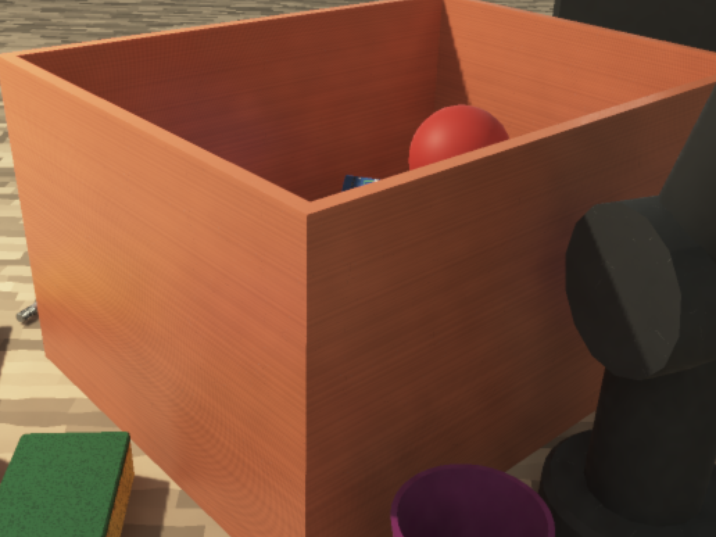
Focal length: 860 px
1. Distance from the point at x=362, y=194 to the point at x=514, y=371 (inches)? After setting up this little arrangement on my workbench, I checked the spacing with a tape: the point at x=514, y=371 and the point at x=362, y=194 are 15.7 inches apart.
15.7 inches.
